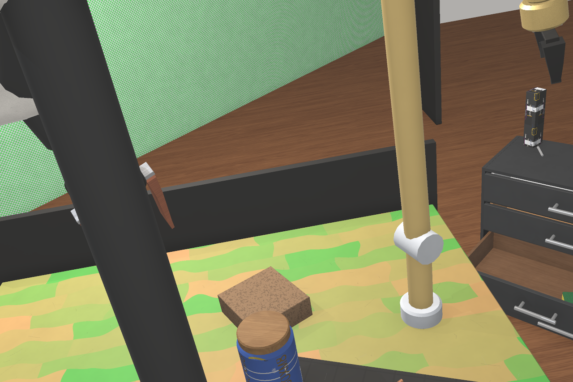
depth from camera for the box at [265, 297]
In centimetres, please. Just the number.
101.1
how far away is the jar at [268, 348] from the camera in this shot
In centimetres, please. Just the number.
76.4
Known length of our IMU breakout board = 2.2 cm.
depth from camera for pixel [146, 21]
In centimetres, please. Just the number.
321.2
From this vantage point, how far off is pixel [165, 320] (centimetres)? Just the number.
39.5
